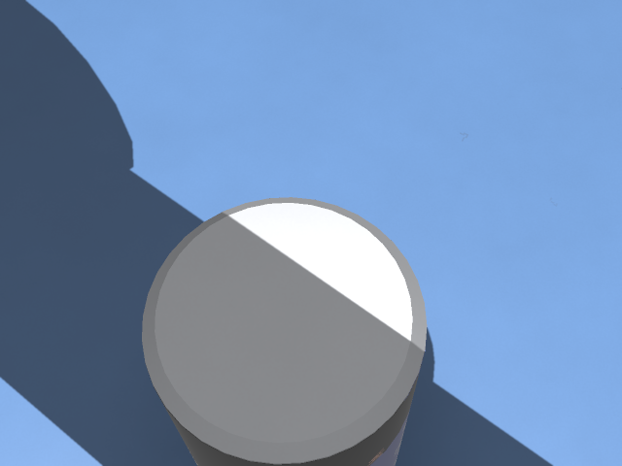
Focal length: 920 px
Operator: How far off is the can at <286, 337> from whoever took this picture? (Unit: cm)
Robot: The depth is 23.2 cm.
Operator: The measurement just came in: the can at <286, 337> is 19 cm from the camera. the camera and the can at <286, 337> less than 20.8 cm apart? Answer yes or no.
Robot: Yes.
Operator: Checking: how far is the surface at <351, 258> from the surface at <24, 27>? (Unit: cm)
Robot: Straight line: 20.6 cm.
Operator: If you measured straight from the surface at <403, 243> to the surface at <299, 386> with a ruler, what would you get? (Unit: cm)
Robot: It comes to 12.3 cm.
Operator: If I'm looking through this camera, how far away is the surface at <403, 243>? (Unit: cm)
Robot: 30 cm.
